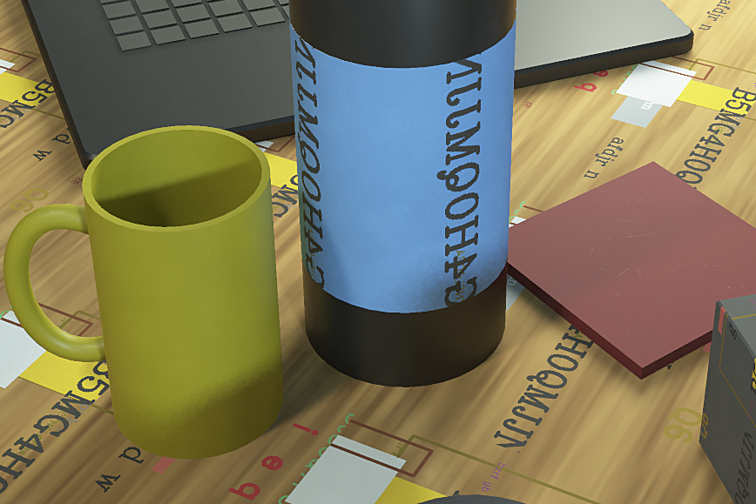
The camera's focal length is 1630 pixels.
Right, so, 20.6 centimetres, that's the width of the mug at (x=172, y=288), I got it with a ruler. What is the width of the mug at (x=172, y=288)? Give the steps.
Actual span ≈ 20.6 cm (your figure)
So the width is 20.6 cm.
